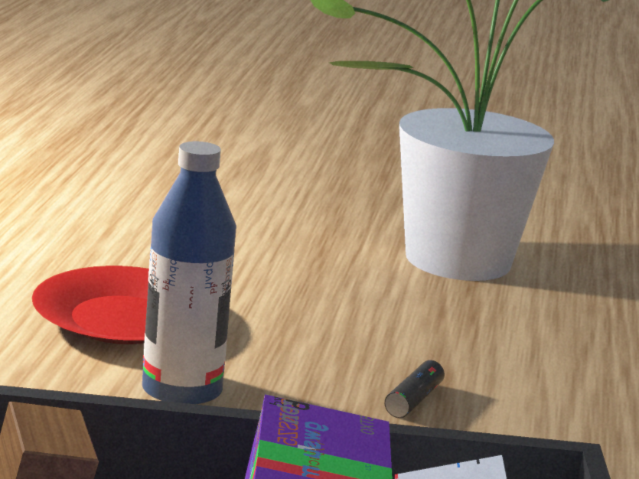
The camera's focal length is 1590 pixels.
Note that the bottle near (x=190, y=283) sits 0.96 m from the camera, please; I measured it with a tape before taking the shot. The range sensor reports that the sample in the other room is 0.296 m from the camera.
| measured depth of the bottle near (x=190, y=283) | 0.96 m |
